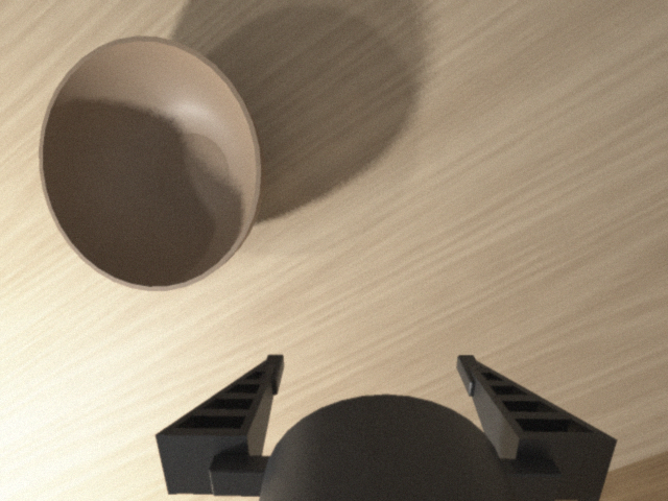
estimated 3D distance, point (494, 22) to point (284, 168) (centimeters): 16.5
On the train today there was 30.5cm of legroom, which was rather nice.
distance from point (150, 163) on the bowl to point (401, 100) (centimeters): 19.3
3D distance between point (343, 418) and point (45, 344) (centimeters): 36.4
